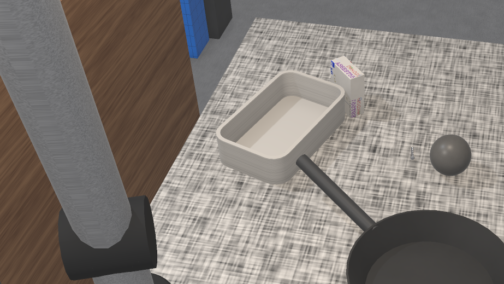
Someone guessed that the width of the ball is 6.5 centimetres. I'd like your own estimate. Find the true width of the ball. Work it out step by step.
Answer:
Distance from the camera ≈ 121.1 cm
Opposite edges: (430, 155), (471, 155)
Apparent span = 471 − 430 = 41 px
Focal length ≈ 750 px
Physical span = distance from the camera × apparent span ÷ focal length = 121.1 × 41 ÷ 750 = 6.6 cm
